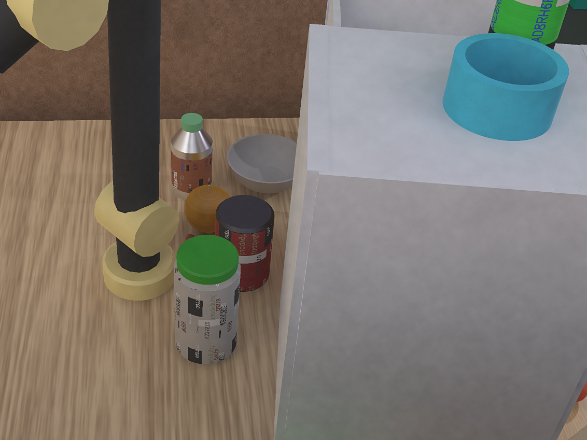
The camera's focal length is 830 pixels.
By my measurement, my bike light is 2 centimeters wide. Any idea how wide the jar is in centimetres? 7.2
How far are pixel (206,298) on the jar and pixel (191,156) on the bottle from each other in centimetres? 31.4
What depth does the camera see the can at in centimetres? 101.6
